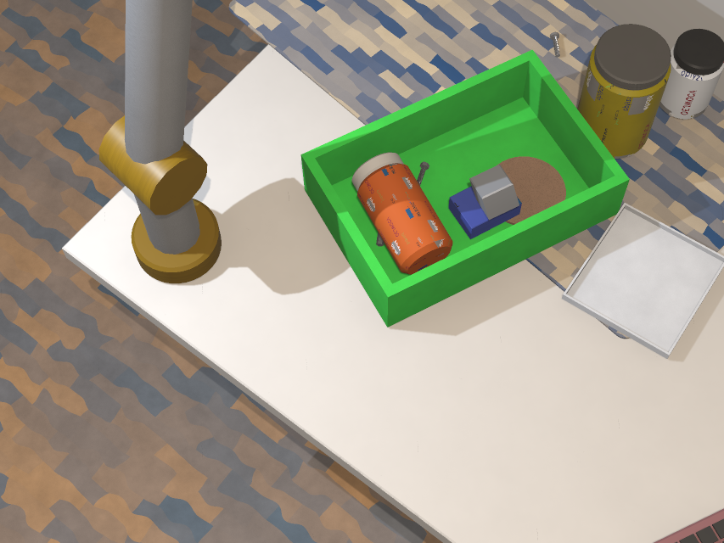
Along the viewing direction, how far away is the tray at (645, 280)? ~1.4 meters
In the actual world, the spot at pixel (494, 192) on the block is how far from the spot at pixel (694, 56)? ~0.3 meters
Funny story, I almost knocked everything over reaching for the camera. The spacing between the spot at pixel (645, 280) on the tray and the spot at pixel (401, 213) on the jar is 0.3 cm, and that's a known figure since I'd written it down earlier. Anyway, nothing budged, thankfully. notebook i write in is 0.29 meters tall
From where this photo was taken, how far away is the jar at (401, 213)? ~1.3 meters
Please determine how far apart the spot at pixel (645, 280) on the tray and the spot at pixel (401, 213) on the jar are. It looks closer to 0.3 meters, so I'd double-check that 0.3 cm.
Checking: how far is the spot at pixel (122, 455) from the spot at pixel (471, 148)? ~1.1 meters
